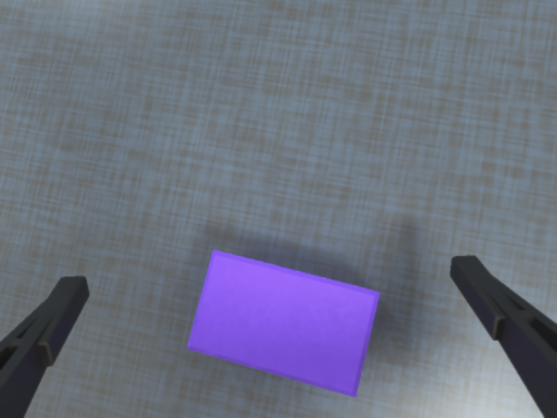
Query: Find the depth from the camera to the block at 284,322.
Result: Close to 5.9 inches.
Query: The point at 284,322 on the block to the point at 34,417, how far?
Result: About 4.3 inches apart.
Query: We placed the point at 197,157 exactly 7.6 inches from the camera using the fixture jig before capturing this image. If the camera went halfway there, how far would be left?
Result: That would be 3.8 inches.
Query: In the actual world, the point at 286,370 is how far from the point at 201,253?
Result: 2.3 inches
